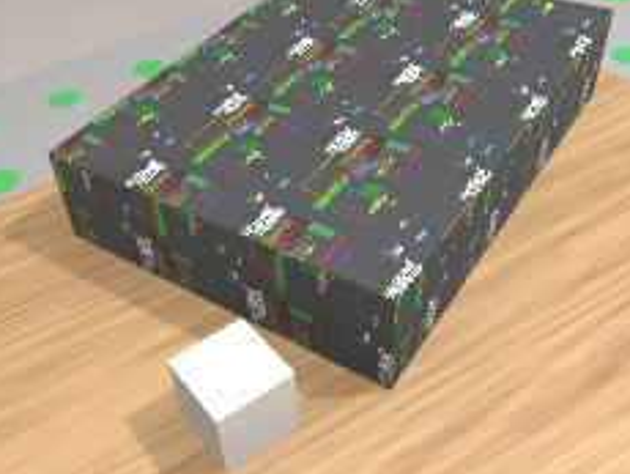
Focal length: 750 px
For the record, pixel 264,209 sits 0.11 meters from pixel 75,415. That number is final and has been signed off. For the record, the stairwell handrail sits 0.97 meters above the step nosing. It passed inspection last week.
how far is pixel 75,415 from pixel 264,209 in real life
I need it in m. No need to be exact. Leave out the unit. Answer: 0.11
